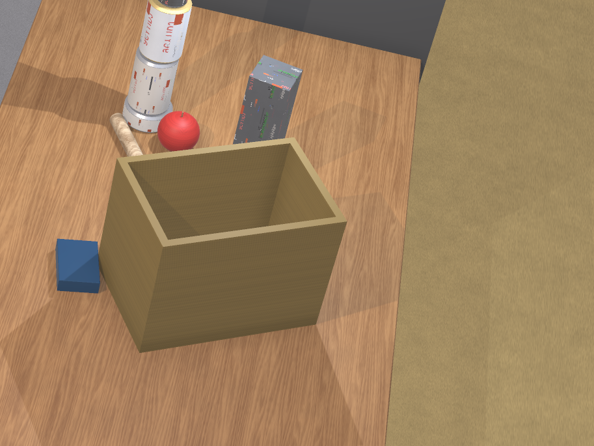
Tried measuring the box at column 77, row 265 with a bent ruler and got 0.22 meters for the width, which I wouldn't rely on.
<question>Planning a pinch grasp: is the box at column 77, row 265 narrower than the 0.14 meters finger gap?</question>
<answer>Yes</answer>
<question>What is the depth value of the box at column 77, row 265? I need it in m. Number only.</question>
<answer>2.89</answer>
